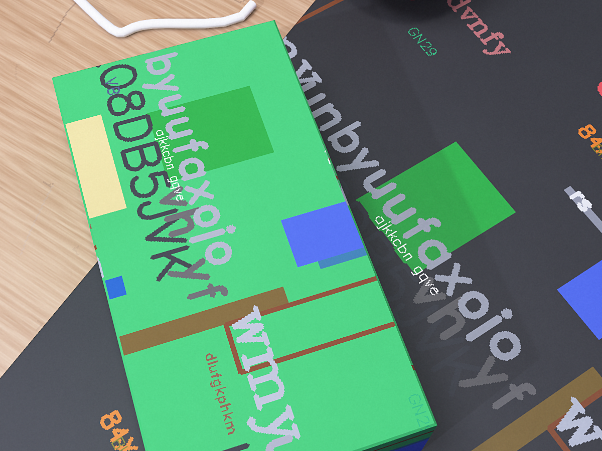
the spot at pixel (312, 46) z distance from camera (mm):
391
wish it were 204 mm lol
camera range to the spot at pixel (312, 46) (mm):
391
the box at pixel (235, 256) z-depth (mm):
301
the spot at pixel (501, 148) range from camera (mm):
368
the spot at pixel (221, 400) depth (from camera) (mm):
278
